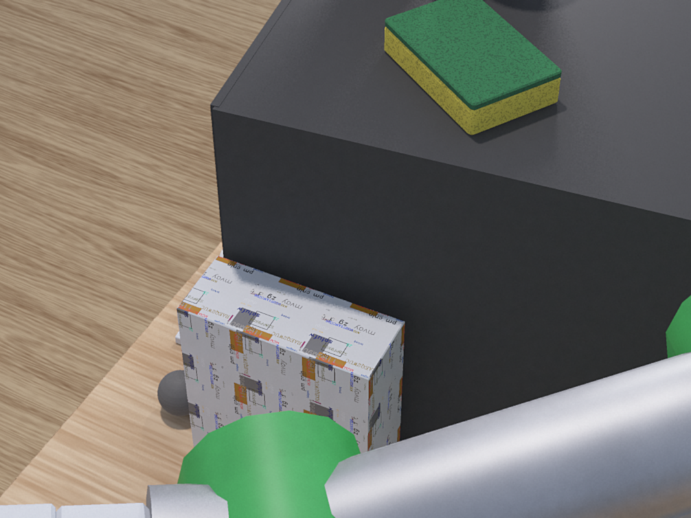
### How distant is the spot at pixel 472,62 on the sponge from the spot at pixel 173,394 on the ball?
~407 mm.

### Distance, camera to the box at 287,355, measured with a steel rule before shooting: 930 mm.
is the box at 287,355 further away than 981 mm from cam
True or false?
False.

